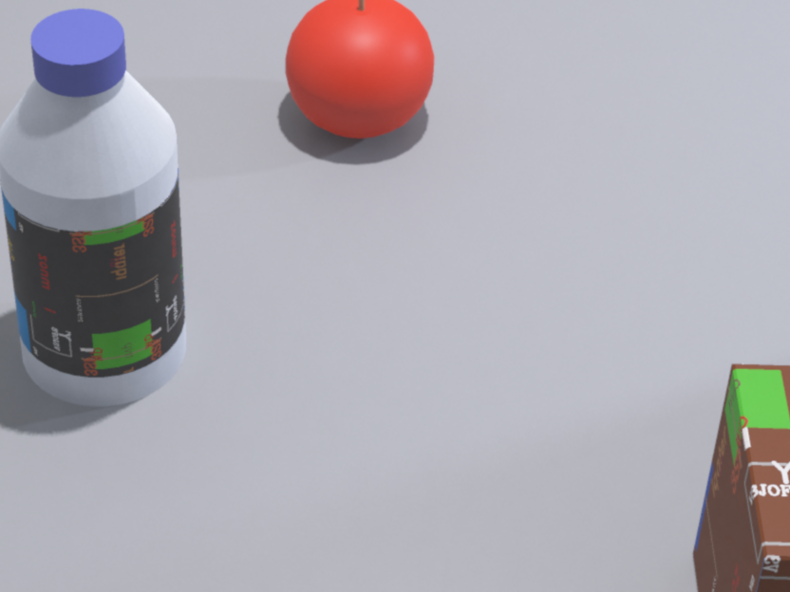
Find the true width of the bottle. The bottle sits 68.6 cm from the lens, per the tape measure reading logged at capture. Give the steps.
Depth = 68.6 cm, as given
Opposite edges: (4, 212), (179, 202)
Span in pixels = √((179 - 4)² + (212 - 202)²) = 175 px
Focal length ≈ 2050 px
True span = depth × span in pixels / focal length = 68.6 × 175 / 2050 = 5.9 cm
